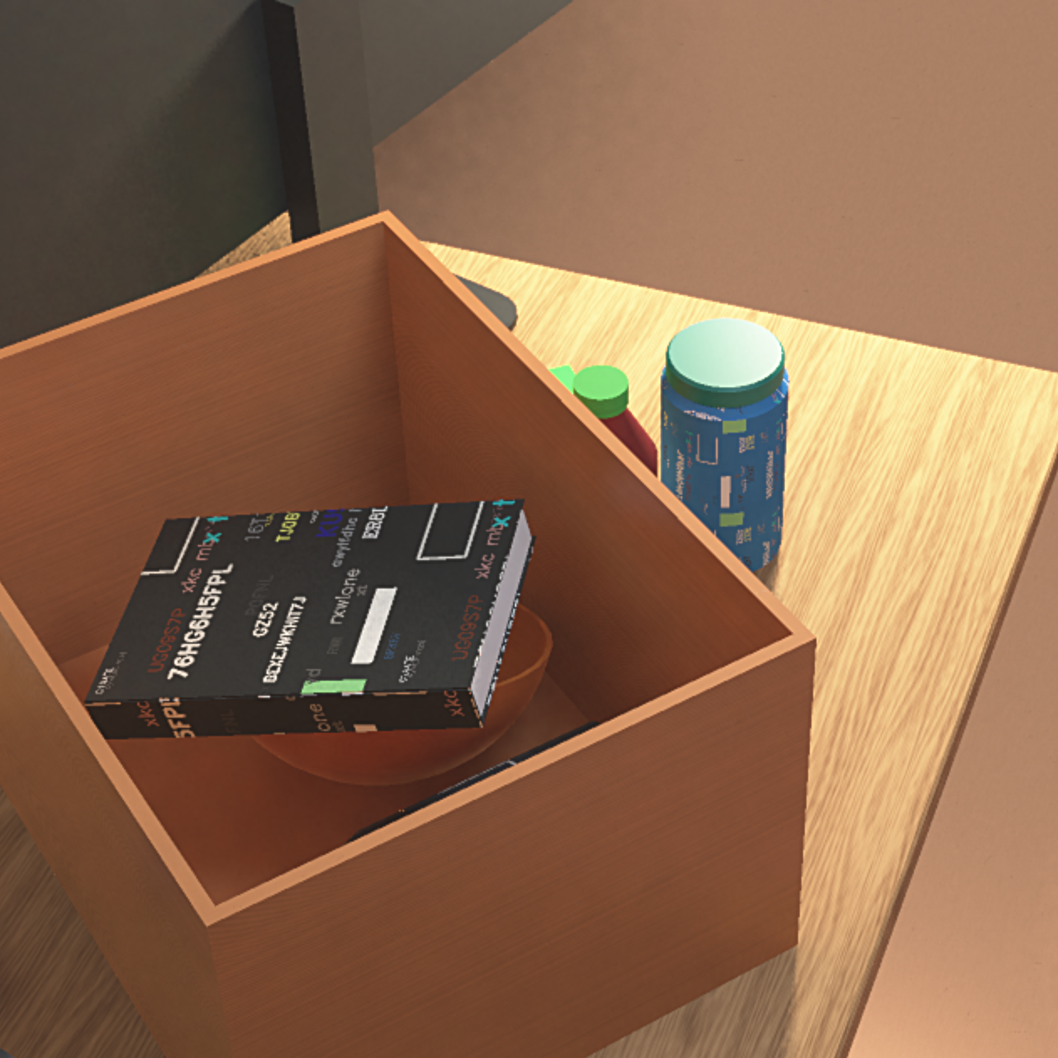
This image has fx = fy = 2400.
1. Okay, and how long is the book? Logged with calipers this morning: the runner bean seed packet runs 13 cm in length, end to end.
It measures roughly 20.3 cm.
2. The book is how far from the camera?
Its depth is about 118 cm.
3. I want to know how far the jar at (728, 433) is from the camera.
It's 134.1 cm away.
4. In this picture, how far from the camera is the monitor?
About 134.8 cm from the camera.
